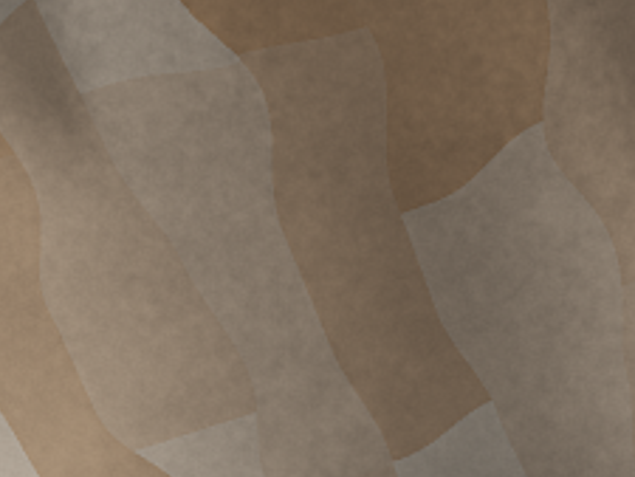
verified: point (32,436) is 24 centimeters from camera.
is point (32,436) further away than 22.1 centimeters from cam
Yes

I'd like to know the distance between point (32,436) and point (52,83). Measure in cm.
9 centimeters

